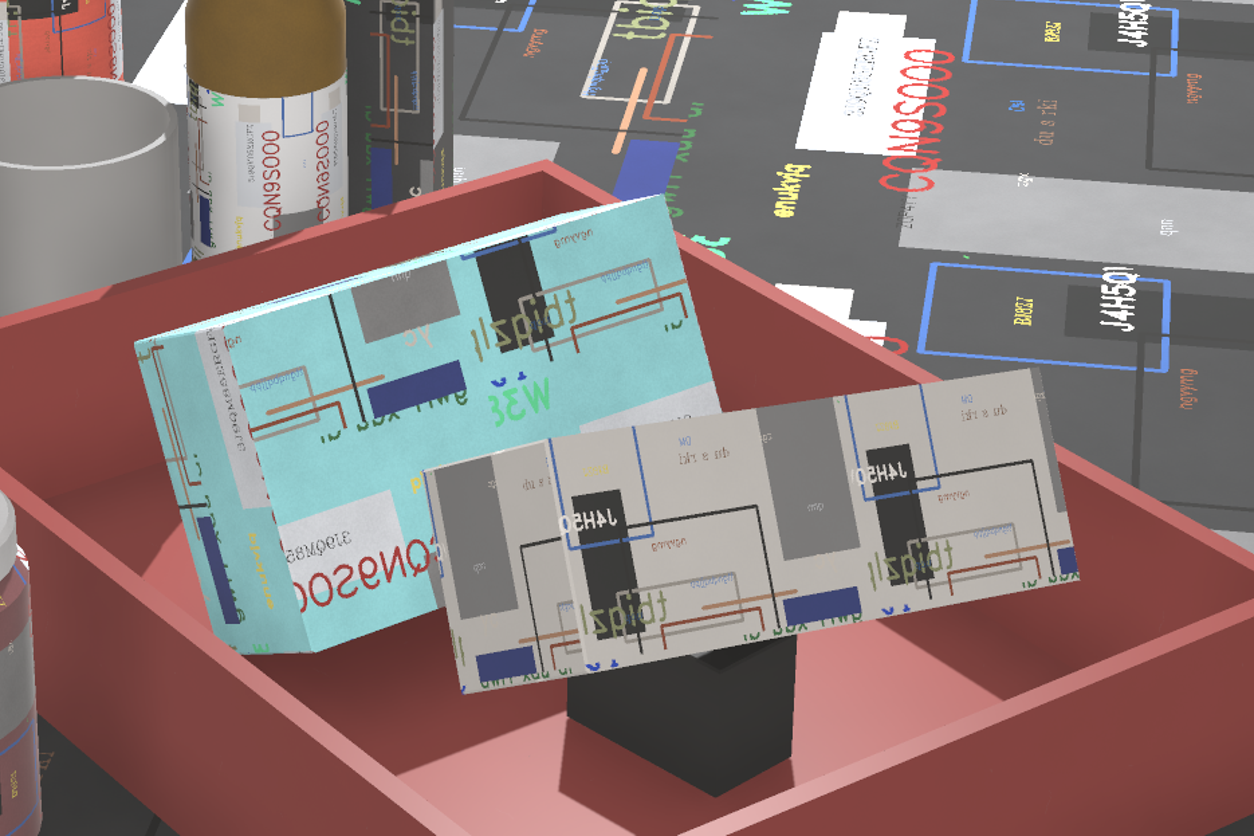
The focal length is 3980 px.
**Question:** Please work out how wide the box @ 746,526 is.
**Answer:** Somewhere near 0.068 meters.

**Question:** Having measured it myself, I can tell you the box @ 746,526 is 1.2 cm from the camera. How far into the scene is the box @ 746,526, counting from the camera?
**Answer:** Roughly 1.173 meters. The 1.2 cm figure must have the wrong number or unit.

